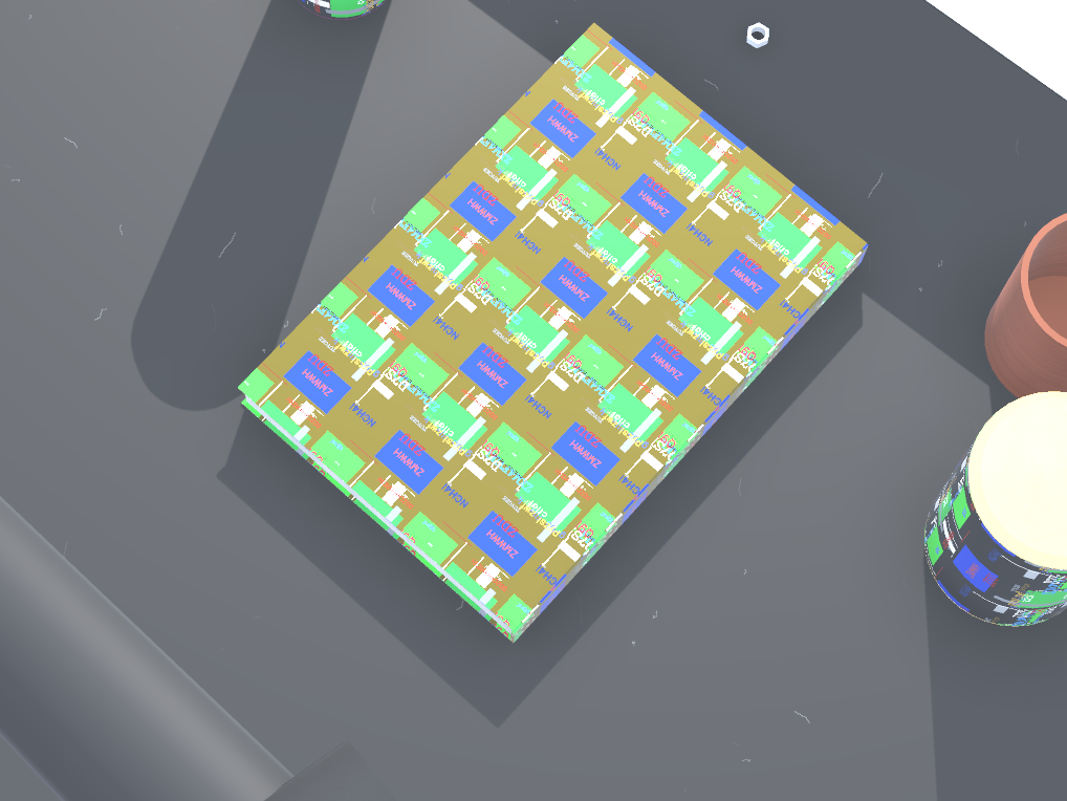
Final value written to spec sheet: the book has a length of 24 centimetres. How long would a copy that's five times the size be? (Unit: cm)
120 centimetres.
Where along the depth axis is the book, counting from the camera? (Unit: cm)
116.1 centimetres.
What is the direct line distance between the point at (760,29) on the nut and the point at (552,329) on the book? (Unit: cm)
18.7 centimetres.
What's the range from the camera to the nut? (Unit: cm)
123 centimetres.
